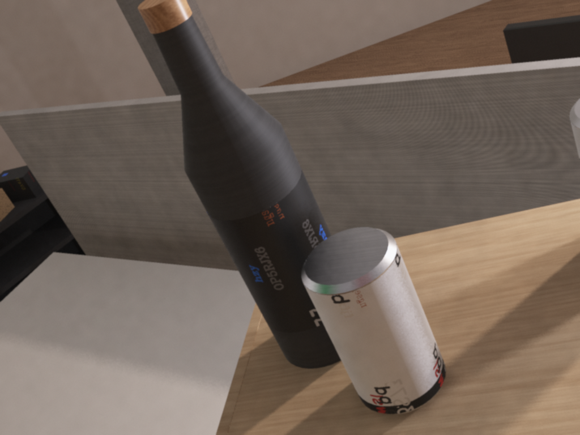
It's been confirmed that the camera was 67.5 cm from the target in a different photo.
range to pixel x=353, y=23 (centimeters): 394.4
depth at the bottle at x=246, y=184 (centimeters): 54.3
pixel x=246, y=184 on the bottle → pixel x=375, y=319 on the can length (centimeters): 12.5
